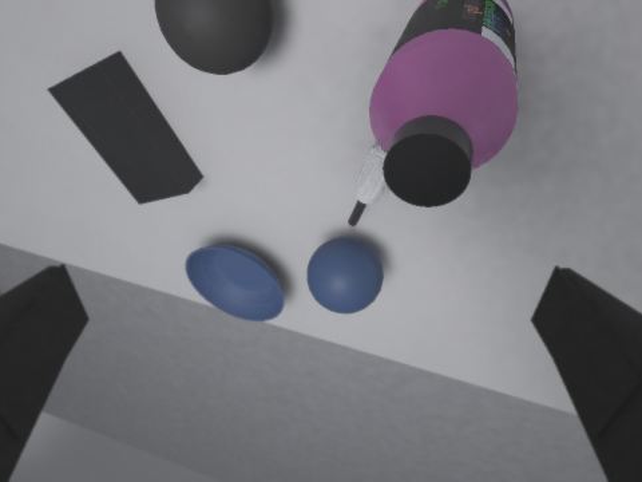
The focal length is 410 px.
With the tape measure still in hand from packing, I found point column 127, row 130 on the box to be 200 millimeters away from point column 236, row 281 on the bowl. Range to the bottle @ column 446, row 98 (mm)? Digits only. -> 144
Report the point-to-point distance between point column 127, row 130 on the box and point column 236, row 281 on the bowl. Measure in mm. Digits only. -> 200
